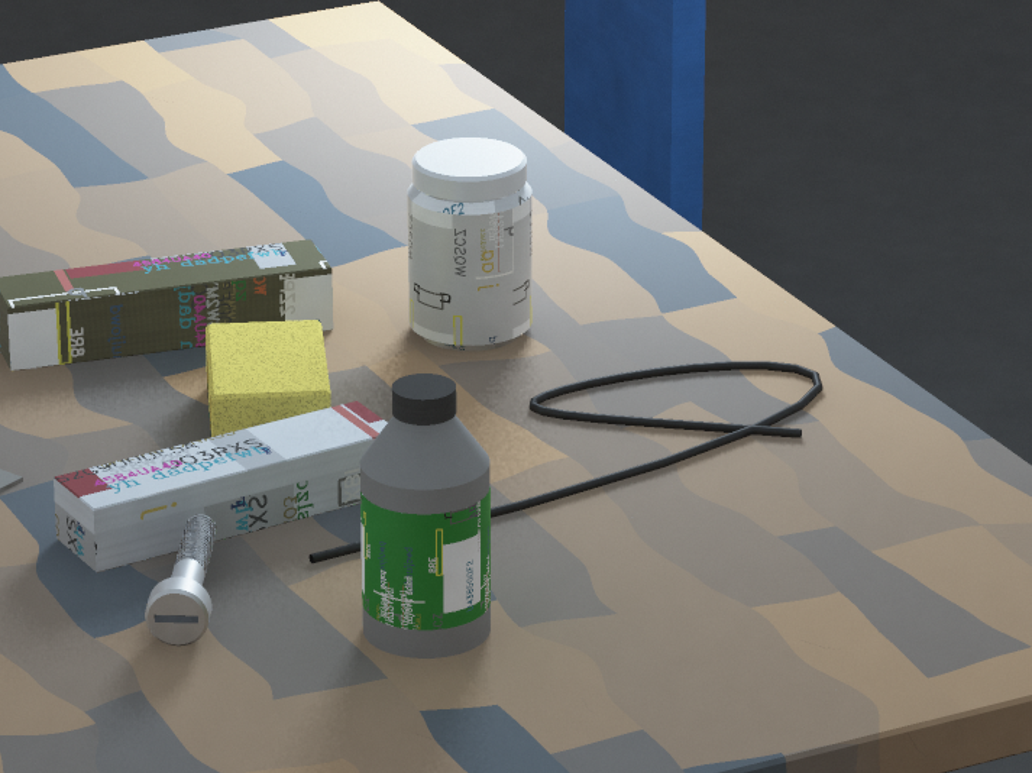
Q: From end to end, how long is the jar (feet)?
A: 0.4
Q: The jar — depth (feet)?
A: 8
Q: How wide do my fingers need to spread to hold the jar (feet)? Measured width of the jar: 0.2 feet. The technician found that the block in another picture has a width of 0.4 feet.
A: 0.2
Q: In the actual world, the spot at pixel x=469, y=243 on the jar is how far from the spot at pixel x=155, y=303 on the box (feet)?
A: 0.5
